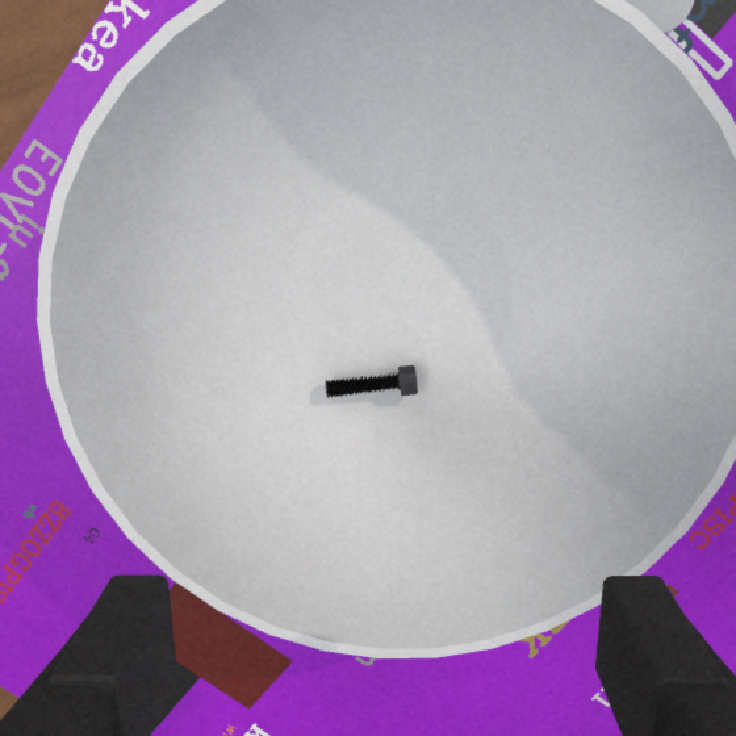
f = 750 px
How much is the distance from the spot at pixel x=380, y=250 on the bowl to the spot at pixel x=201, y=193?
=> 5.5 centimetres
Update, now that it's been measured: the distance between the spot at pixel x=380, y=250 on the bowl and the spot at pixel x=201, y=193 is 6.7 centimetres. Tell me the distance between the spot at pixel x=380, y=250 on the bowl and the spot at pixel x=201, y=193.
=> 6.7 centimetres
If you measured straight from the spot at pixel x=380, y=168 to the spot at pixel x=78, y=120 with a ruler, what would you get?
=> 11 centimetres
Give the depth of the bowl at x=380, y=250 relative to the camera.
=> 27.6 centimetres
